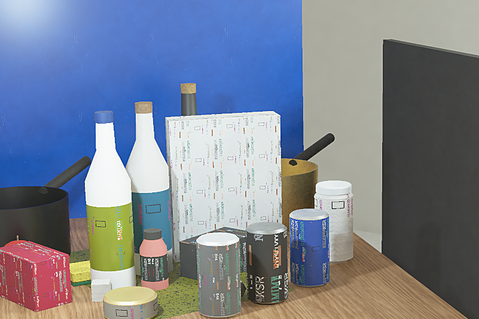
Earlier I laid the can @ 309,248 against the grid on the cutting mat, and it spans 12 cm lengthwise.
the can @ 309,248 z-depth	156 cm
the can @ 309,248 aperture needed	6 cm
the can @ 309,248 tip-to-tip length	12 cm
